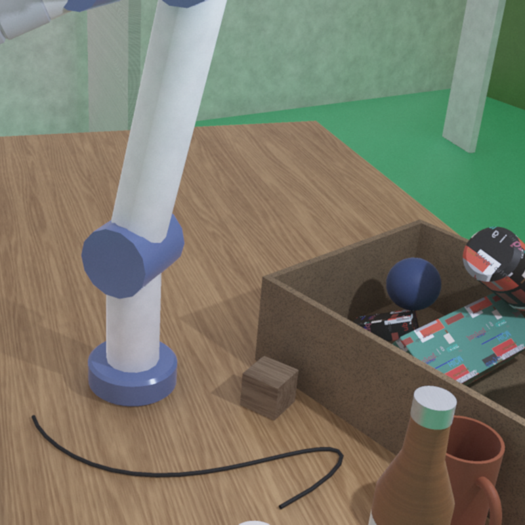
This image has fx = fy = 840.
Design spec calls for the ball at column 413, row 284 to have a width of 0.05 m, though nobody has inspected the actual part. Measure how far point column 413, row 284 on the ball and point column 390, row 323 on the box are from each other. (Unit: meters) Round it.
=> Close to 0.06 m.
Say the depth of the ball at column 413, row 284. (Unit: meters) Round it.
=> Looks like 1.03 m.
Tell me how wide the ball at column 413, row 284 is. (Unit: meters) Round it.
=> Maybe 0.07 m.
